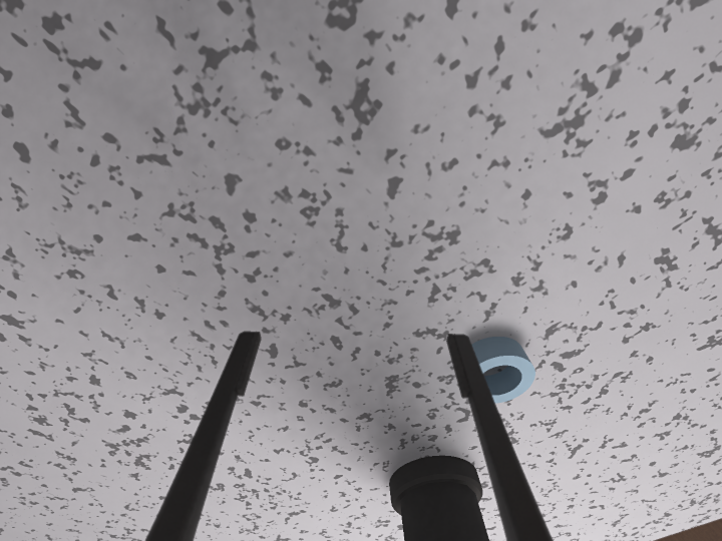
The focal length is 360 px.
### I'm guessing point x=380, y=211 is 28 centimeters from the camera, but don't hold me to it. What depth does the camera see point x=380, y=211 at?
20.4 centimeters

